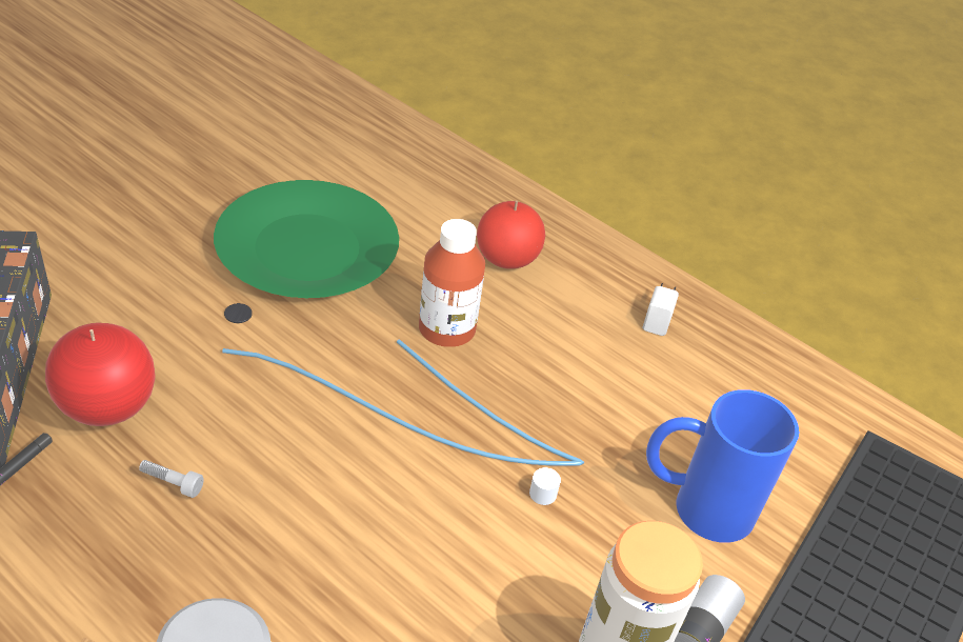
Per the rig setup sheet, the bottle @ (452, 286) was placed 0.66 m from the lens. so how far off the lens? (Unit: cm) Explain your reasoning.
Depth ≈ 66.0 cm (from the question)
Answer: 66.0 cm
